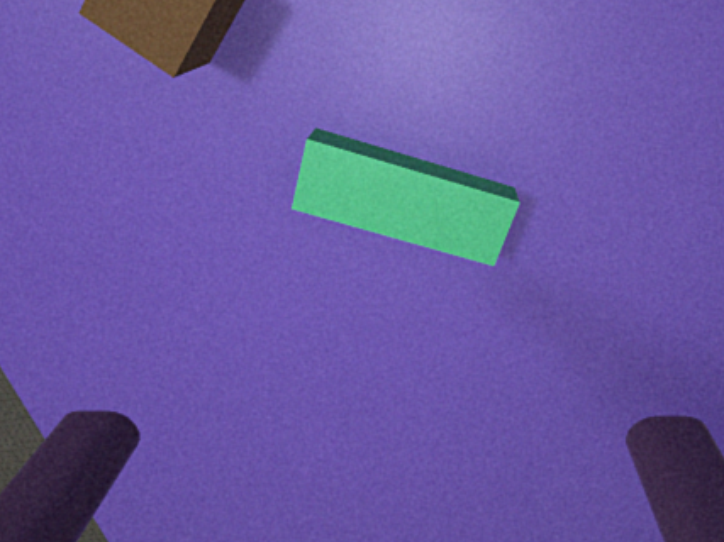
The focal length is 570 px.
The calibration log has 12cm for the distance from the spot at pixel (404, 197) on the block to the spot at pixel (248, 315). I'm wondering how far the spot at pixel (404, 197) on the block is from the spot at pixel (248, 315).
12cm
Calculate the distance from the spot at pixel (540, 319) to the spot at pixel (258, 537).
25.5cm
